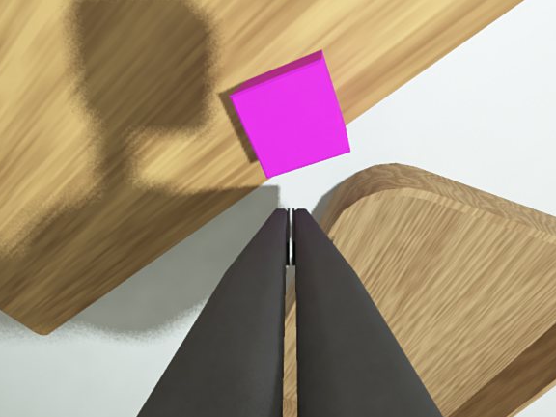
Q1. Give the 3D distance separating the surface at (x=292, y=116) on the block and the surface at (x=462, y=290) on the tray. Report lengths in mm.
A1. about 157 mm

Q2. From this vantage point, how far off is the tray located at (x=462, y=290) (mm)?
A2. about 199 mm

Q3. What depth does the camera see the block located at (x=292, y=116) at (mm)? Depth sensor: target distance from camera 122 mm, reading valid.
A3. 122 mm

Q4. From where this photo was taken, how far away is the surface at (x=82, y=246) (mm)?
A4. about 219 mm

